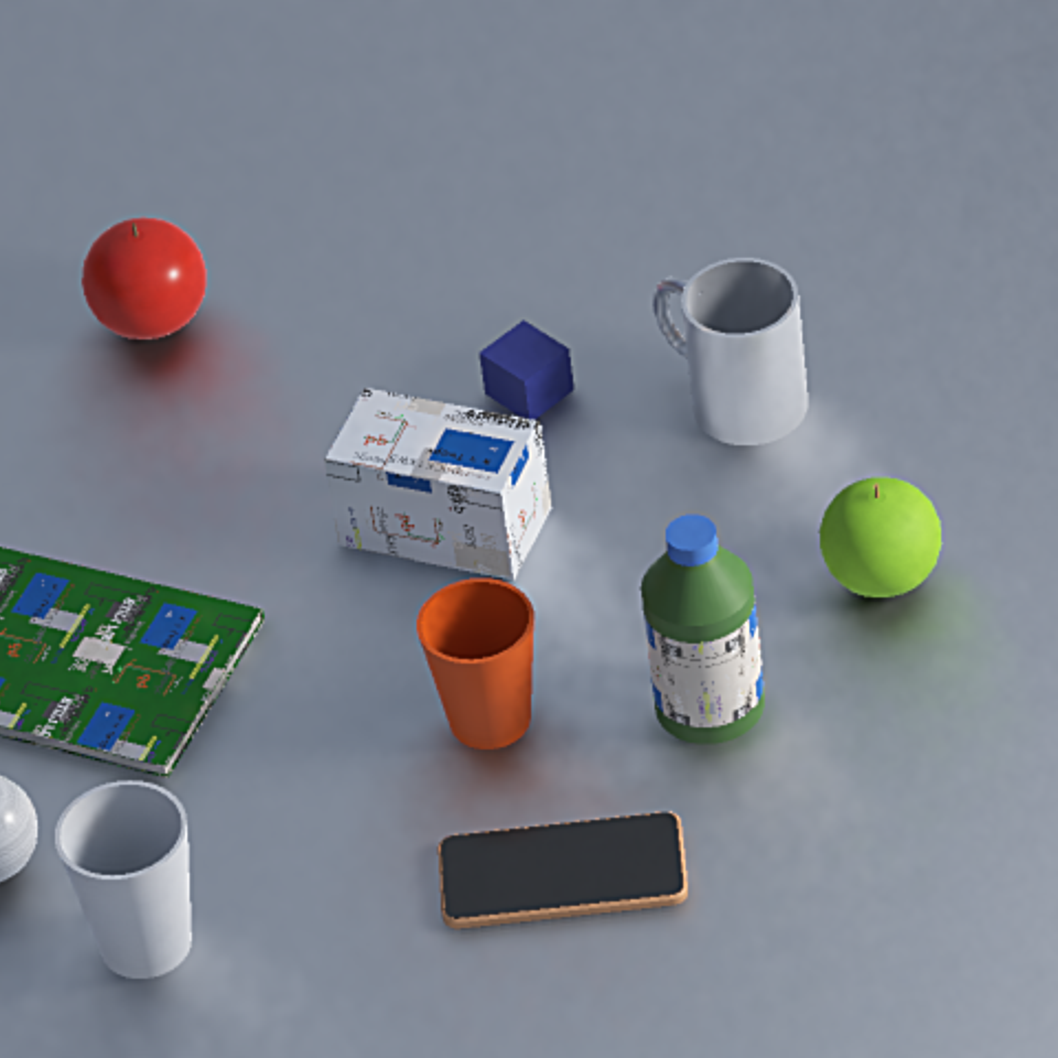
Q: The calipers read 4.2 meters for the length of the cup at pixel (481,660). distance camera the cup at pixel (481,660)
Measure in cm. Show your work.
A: 4.2 meters can't be right, so I'll go by the picture.
Actual span ≈ 9.9 cm
Endpoints: (474, 580), (474, 746)
Span in the image = 746 - 580 = 166 px
Focal length ≈ 5890 px
Distance = focal length * actual span / span in the image = 5890 * 9.9 / 166 = 351.3 cm
